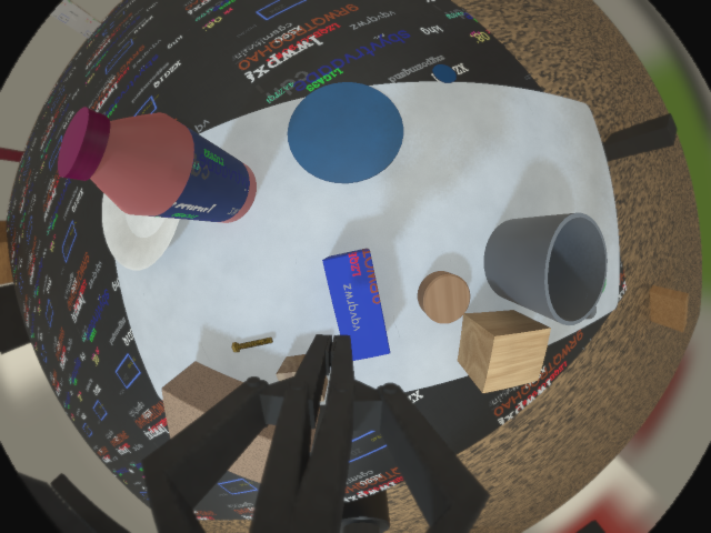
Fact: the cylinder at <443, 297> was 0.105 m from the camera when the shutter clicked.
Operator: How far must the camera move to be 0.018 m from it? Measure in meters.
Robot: 0.087 m.
